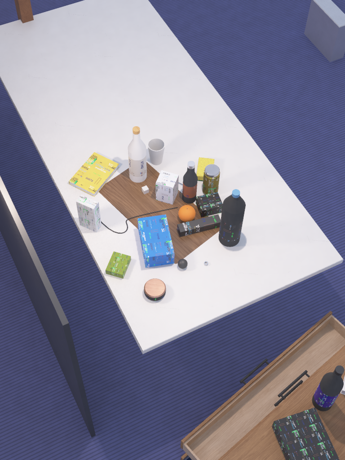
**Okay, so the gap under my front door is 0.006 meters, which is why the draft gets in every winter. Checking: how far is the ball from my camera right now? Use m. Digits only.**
2.73

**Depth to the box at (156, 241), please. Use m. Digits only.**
2.74

